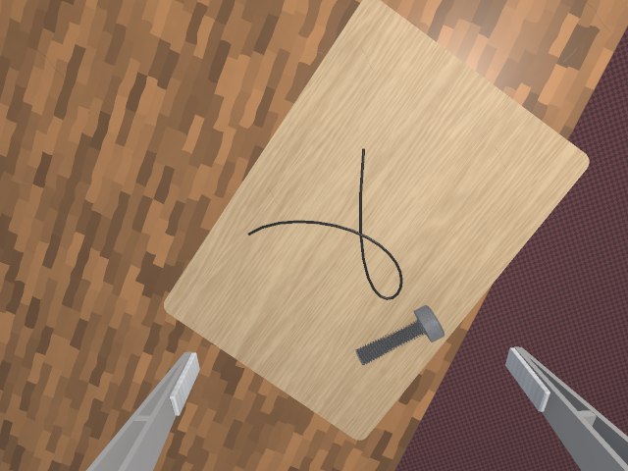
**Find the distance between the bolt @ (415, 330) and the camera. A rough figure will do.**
0.35 m

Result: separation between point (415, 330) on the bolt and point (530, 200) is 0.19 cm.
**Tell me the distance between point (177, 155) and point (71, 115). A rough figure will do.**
0.13 m

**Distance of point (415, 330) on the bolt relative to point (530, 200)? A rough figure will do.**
It looks closer to 0.19 m, so I'd double-check that 0.19 cm.

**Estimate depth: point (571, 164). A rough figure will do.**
0.34 m

